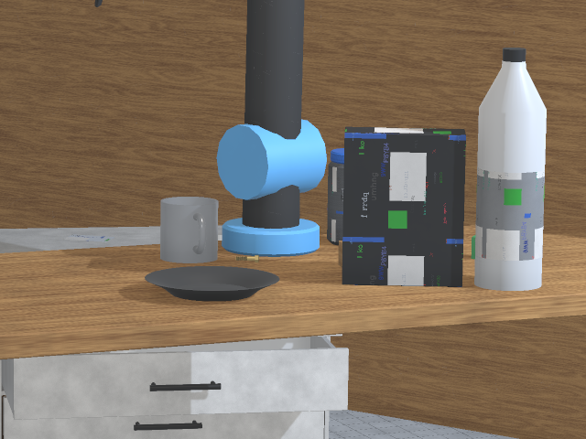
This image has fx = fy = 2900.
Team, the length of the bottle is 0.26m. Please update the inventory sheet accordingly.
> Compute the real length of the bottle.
It's 0.26m long.
